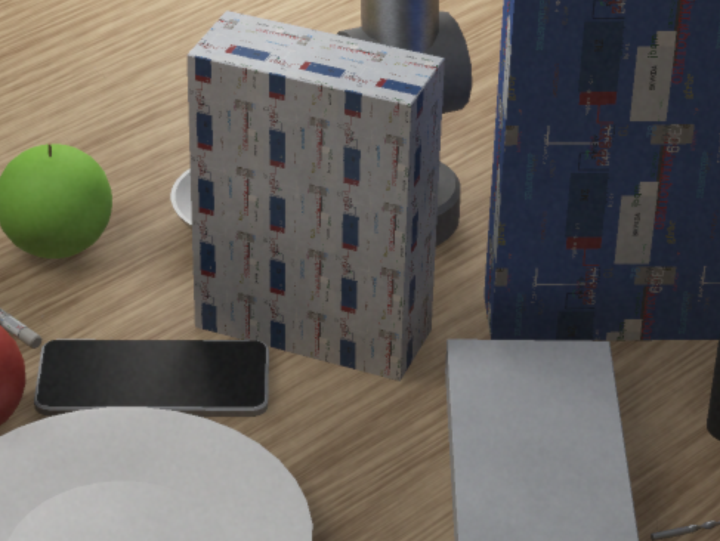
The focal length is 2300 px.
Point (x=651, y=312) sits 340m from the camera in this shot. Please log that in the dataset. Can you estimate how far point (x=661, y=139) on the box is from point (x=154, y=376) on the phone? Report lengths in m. It's about 0.37m.
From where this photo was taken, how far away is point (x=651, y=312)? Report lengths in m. About 1.59m, going by the photo. Is 340m a typo?
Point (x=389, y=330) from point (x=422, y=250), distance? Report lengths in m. That's roughly 0.06m.
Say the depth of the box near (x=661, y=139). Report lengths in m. I'd say 1.5m.
